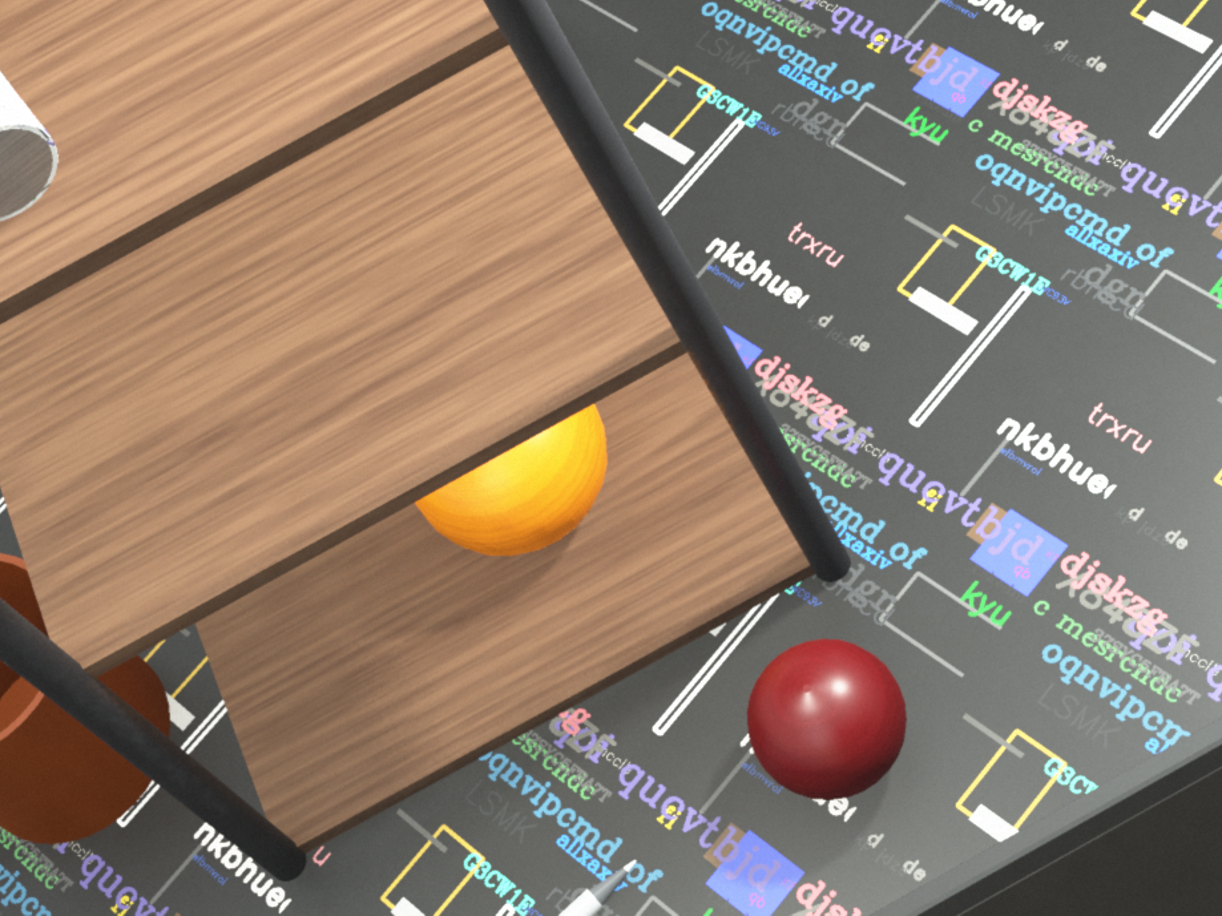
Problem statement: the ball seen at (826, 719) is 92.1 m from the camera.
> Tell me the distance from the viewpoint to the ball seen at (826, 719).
Roughly 92.1 cm. The 92.1 m figure must have the wrong number or unit.
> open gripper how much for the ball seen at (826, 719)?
5.5 cm
